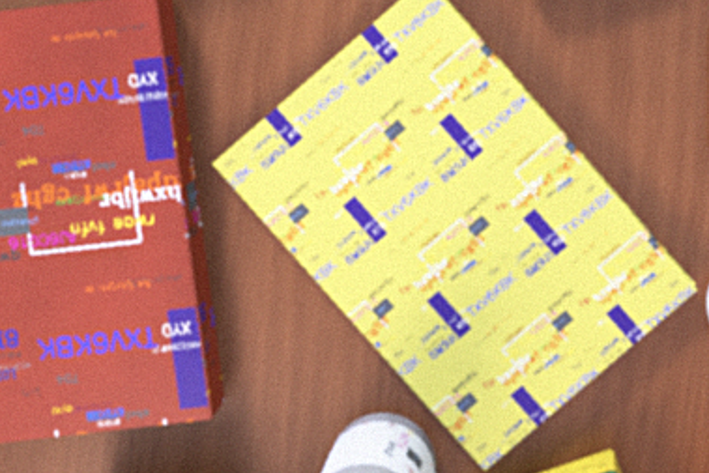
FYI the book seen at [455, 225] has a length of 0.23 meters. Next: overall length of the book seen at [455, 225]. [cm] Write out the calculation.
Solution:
Real size ≈ 23.0 cm (your figure)
There's nothing to calculate: the length is 23.0 cm.
